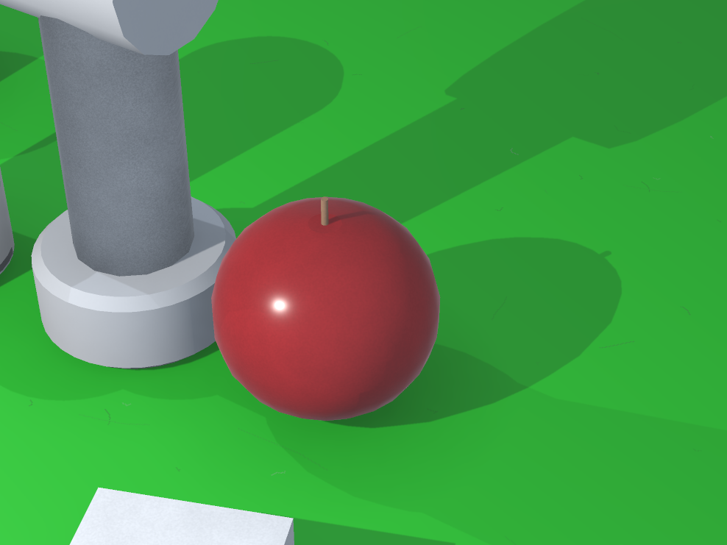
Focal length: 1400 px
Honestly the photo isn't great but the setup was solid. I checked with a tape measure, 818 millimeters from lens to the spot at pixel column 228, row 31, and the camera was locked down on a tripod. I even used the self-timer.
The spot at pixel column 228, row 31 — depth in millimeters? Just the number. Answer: 818
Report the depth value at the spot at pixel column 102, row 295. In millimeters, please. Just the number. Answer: 564
